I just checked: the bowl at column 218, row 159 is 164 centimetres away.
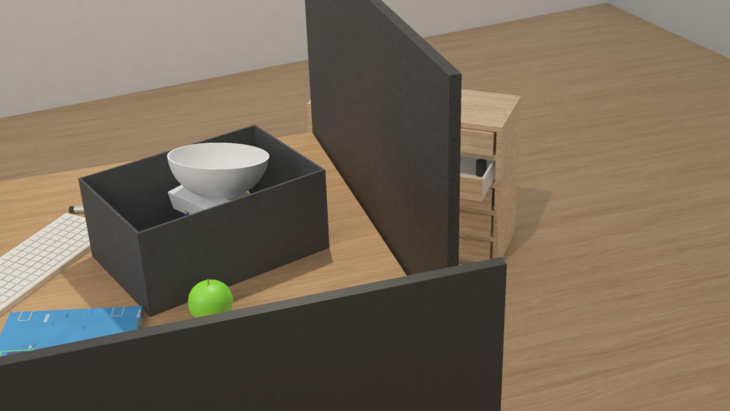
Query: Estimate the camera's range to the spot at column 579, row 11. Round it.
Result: 463 centimetres
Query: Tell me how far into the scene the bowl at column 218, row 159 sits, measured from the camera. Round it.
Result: 164 centimetres
